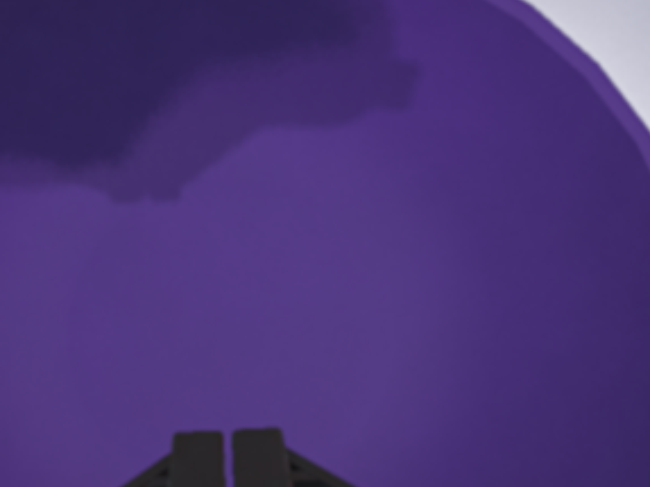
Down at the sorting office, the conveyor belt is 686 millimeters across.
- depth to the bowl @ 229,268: 201 millimeters
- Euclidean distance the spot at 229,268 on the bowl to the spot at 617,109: 82 millimeters
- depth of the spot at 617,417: 193 millimeters
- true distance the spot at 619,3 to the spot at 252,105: 77 millimeters
